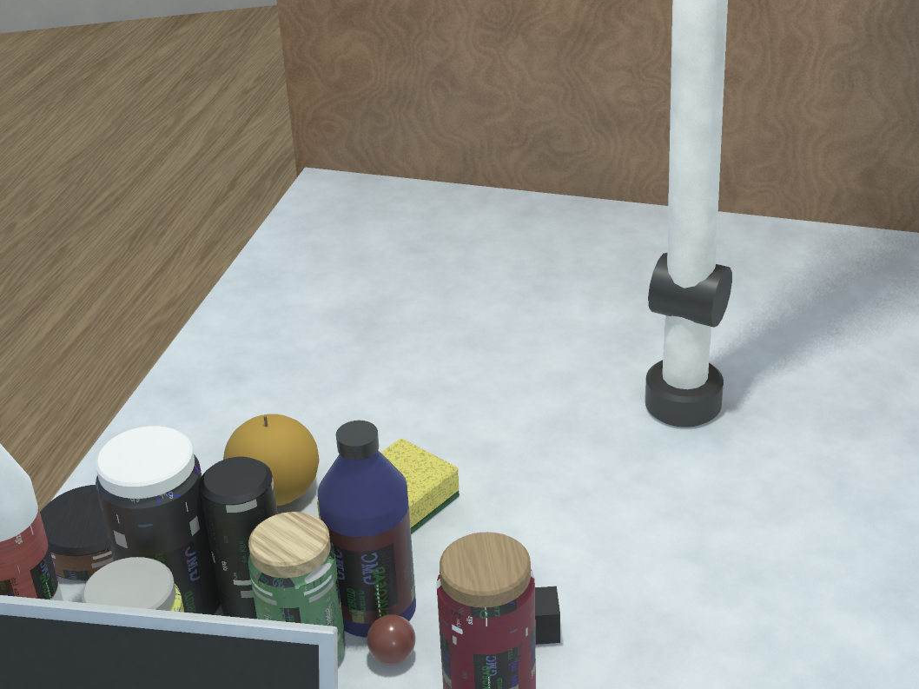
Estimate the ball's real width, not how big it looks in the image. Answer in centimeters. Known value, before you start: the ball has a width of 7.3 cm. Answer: 7.3 cm wide.
